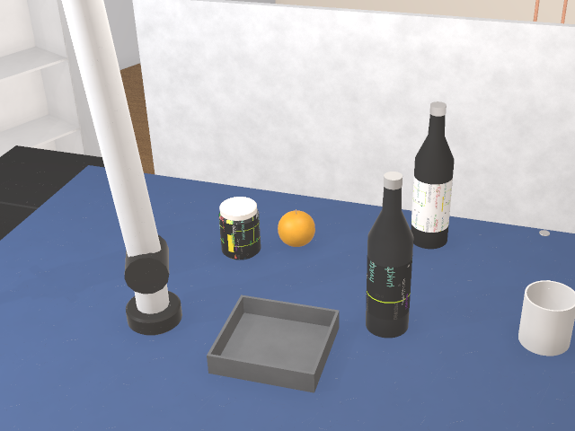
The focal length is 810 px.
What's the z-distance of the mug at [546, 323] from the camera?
That's 133 centimeters.

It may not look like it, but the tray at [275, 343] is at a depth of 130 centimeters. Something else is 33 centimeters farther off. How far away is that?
Going by the figure you gave, it's 163 centimeters.

